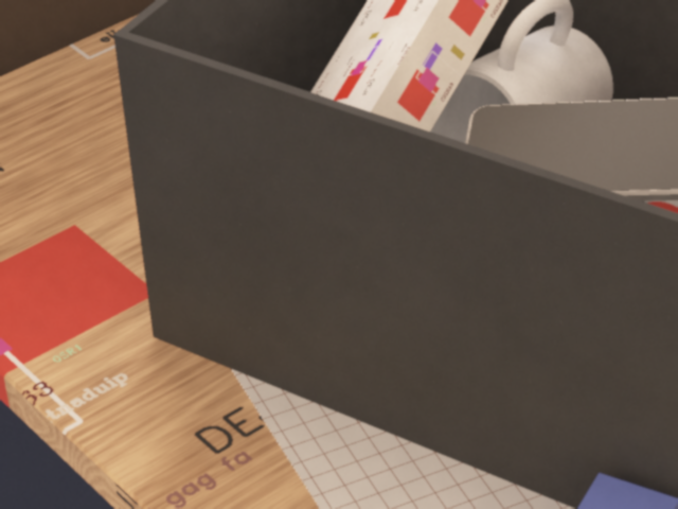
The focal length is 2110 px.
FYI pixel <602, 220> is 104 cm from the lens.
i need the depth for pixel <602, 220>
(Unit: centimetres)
104 cm
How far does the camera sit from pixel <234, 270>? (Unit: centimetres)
122 cm
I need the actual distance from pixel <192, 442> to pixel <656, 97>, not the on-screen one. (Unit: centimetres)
36 cm
